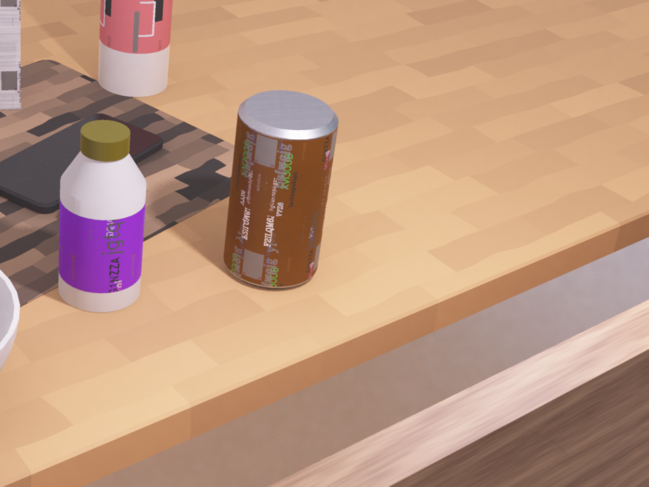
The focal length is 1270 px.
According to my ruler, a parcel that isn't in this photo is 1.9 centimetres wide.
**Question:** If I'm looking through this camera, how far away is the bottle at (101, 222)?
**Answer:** roughly 78.1 centimetres

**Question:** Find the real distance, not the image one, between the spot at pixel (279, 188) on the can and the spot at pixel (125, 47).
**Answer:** roughly 30.7 centimetres

